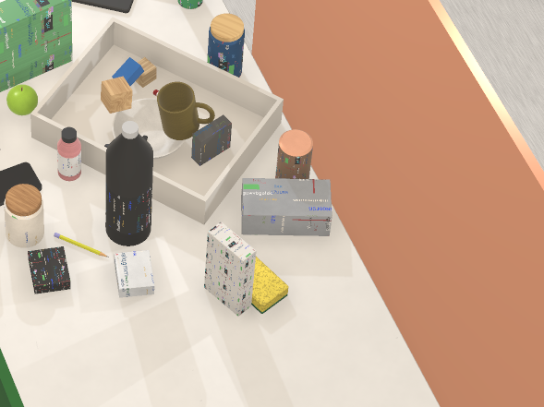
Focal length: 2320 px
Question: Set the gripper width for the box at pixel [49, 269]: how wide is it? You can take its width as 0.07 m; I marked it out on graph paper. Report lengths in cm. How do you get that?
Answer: Real size = 7.0 cm (as stated)
Answer: 7.0 cm
